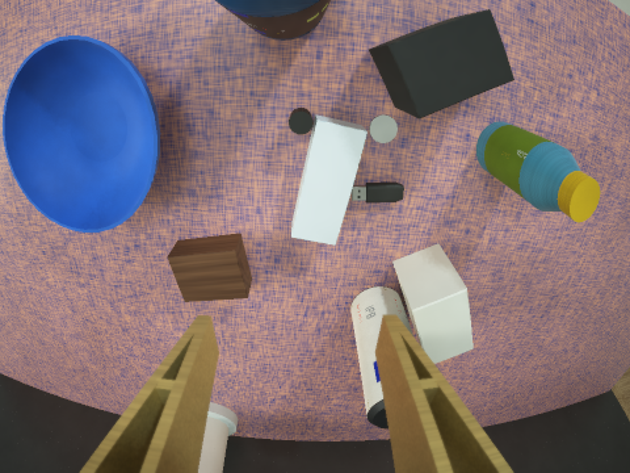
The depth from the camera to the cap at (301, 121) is 220mm.
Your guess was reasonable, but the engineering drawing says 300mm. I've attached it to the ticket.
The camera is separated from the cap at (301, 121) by 300mm.
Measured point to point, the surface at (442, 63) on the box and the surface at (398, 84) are 46mm apart.
